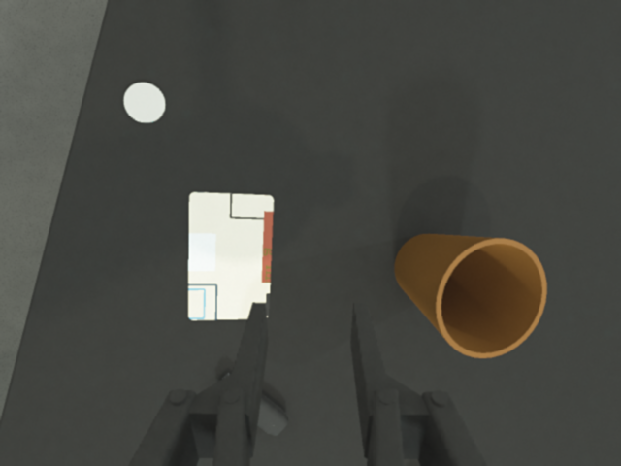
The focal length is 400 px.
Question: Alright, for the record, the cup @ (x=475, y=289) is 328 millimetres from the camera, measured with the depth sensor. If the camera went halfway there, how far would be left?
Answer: 164 millimetres

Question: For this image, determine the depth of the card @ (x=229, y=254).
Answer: 318 millimetres

